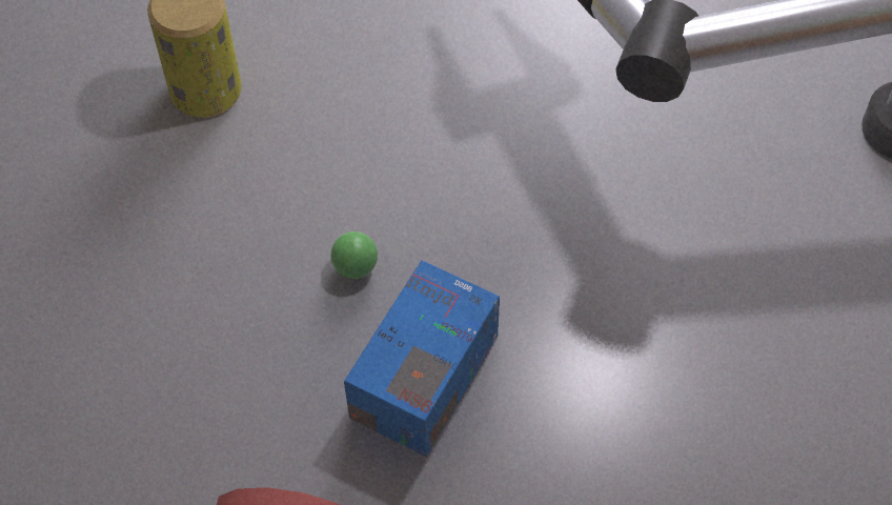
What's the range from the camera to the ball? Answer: approximately 1240 millimeters
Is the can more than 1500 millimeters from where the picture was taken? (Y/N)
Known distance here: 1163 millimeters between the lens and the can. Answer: N
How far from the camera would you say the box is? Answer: approximately 1051 millimeters
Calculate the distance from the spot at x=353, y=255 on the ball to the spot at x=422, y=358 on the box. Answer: approximately 119 millimeters
